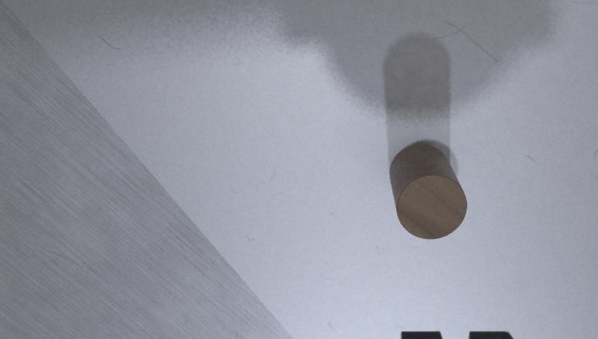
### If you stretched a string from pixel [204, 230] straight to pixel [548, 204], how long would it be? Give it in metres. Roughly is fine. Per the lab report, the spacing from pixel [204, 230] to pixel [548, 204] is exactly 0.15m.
0.15m.

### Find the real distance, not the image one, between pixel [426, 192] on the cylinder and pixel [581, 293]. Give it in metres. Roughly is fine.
0.11m.

